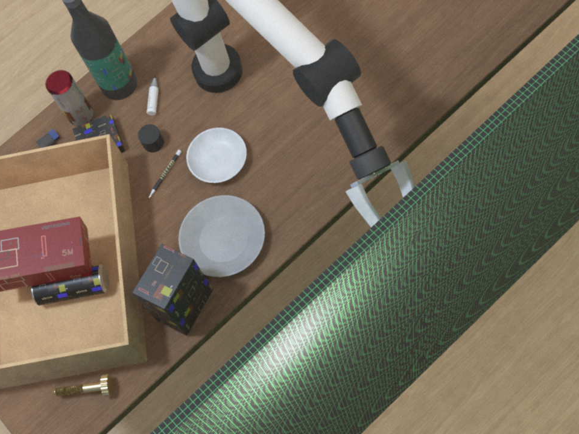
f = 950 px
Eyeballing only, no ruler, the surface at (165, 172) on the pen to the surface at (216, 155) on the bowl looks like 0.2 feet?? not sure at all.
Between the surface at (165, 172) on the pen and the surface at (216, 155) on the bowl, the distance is 0.3 feet.
